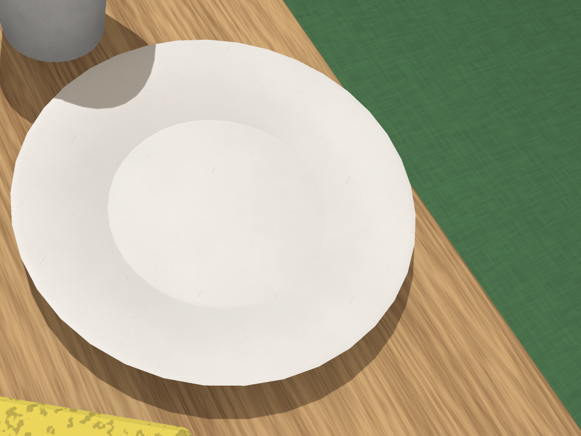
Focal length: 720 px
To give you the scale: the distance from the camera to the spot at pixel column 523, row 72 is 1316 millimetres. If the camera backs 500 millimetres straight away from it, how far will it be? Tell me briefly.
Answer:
That would be 1816 millimetres.
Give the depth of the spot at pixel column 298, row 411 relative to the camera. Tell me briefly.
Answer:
247 millimetres from the camera.
